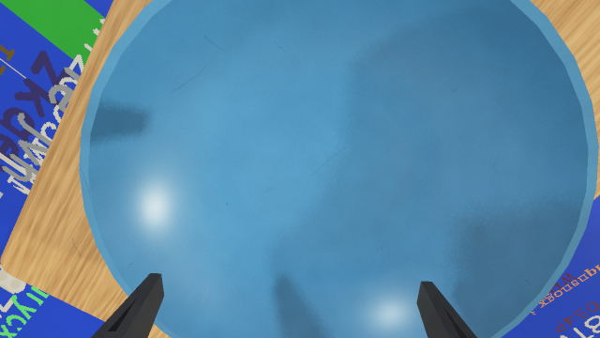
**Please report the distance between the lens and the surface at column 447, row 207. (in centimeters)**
17

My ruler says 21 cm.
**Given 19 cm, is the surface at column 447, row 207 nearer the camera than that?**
no

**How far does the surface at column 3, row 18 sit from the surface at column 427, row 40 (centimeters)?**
20

